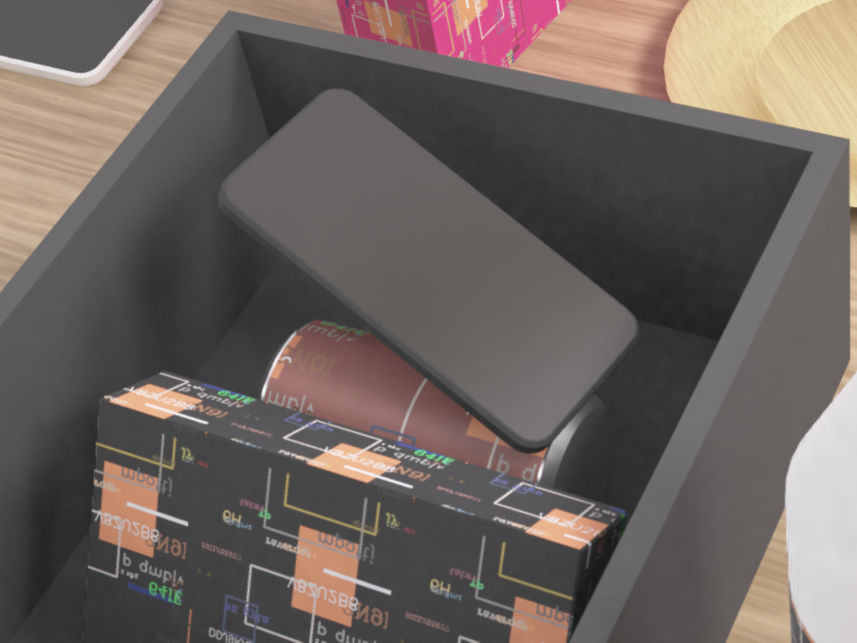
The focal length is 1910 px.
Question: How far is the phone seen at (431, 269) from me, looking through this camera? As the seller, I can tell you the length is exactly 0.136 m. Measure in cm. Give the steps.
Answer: Real size = 13.6 cm (from the question)
Opposite edges: (271, 136), (591, 396)
Apparent size = √((591 - 271)² + (396 - 136)²) = 412 px
Distance from the camera = focal length · real size / apparent size = 1910 · 13.6 / 412 = 63.0 cm
